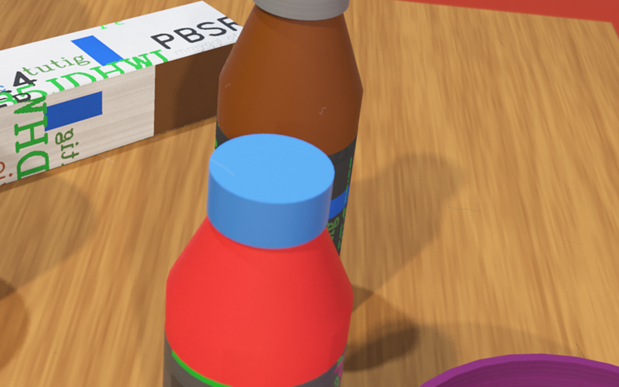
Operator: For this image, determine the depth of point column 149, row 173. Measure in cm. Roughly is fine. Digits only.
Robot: 47
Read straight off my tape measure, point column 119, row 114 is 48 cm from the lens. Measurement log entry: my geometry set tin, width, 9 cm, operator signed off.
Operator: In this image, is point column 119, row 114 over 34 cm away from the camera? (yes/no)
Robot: Yes.
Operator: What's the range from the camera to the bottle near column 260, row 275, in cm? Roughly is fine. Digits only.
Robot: 26
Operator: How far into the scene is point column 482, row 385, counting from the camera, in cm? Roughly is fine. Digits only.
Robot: 33
